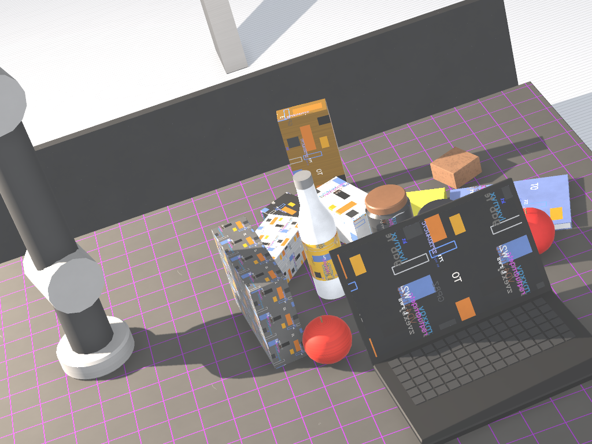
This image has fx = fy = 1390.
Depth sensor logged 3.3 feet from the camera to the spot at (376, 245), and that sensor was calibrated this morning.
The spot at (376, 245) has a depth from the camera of 3.3 feet.
